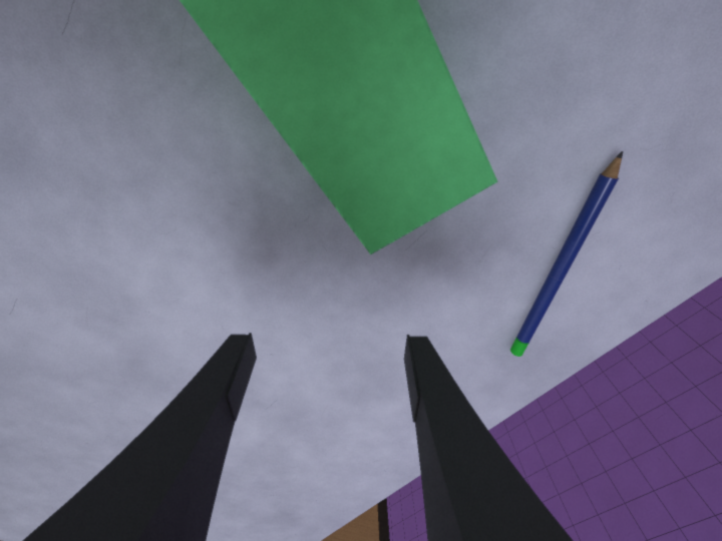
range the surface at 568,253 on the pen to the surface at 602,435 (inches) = 15.7
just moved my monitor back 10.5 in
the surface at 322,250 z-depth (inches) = 7.1
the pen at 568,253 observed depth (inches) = 7
